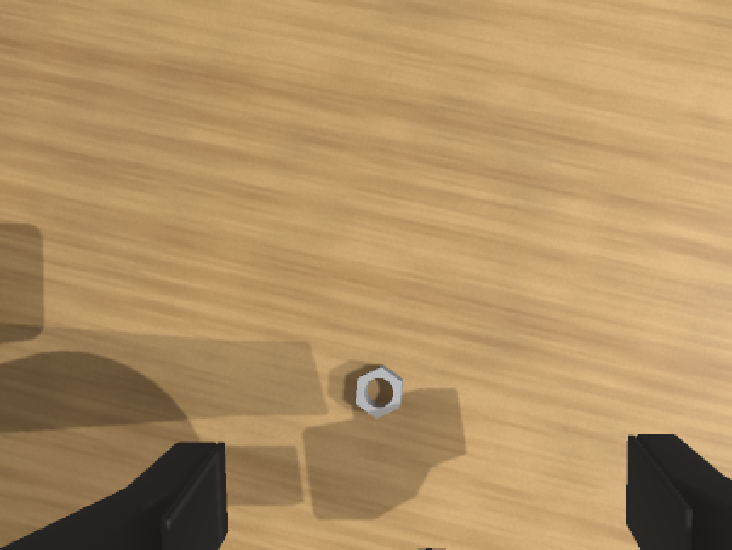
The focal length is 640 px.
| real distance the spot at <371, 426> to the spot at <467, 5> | 13.5 cm |
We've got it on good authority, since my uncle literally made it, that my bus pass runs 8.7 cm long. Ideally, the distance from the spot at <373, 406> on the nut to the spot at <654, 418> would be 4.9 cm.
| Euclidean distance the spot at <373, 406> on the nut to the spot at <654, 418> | 8.3 cm |
